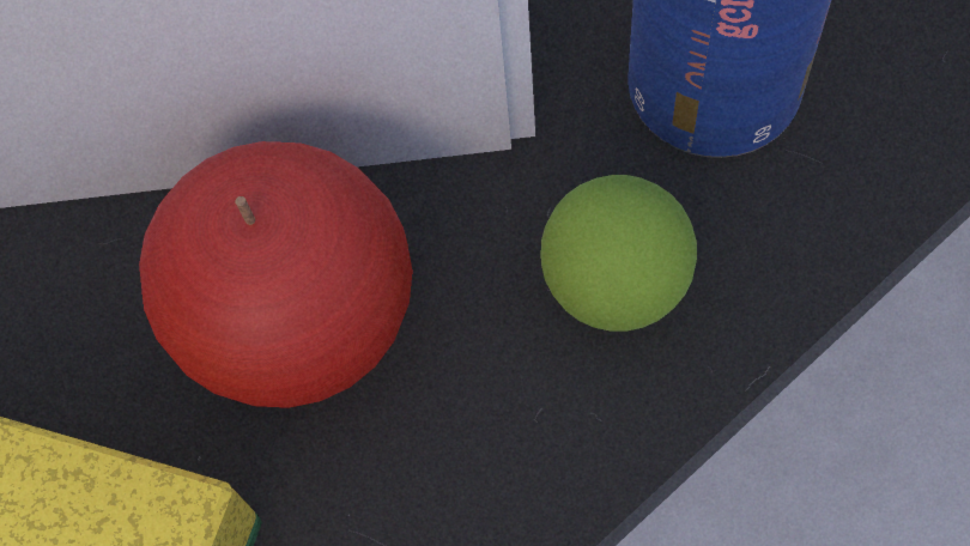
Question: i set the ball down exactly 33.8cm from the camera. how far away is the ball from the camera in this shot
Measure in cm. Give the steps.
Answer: Distance = 33.8 cm (as stated)
Answer: 33.8 cm
